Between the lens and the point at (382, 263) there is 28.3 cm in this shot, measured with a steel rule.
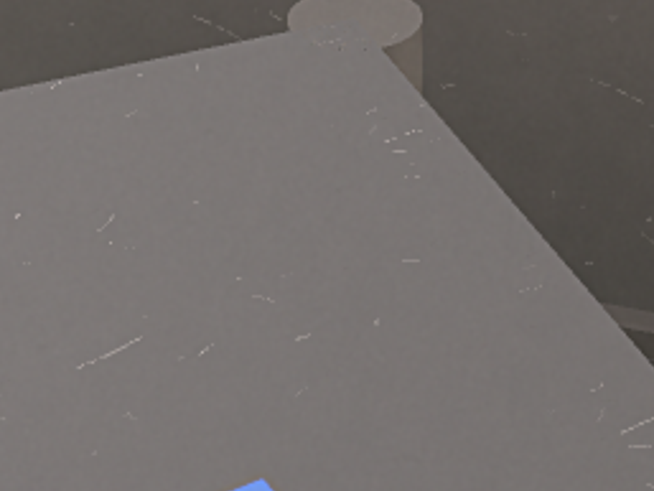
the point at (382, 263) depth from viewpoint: 28.3 cm
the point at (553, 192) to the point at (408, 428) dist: 49.4 cm
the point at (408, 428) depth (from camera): 25.5 cm
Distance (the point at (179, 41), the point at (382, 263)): 48.9 cm
